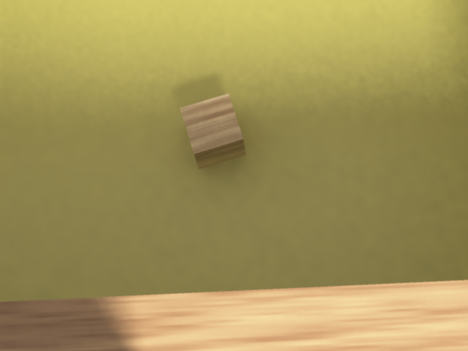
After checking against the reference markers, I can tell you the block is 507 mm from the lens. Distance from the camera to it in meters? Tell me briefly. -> Based on your figure, 0.507 metres.
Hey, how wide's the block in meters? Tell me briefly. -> 0.023 metres
